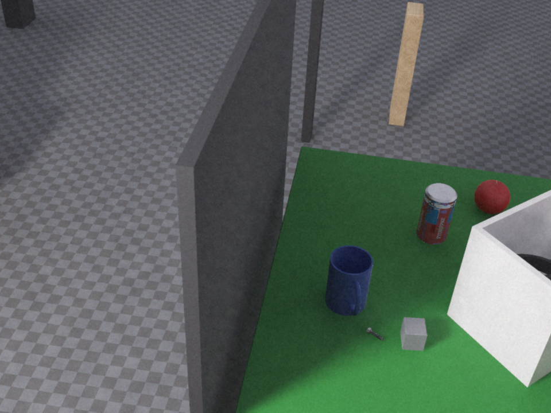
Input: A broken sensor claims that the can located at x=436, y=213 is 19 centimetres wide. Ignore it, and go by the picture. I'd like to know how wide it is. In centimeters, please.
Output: 6 centimetres or so.
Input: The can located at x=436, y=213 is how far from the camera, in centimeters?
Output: Maybe 141 centimetres.
